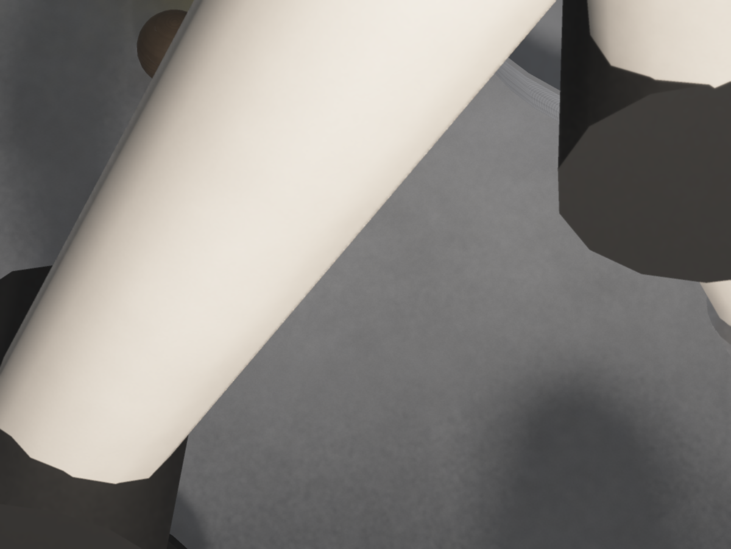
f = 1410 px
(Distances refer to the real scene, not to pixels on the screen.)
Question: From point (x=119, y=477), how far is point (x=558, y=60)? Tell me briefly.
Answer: Straight-line distance, point (x=119, y=477) to point (x=558, y=60): 47 centimetres.

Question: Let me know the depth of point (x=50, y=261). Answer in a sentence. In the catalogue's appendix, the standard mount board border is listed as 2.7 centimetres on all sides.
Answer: The z-distance from the camera to point (x=50, y=261) is 67.8 centimetres.

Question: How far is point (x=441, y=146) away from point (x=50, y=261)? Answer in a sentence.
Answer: From point (x=441, y=146) to point (x=50, y=261) it is 21.2 centimetres.

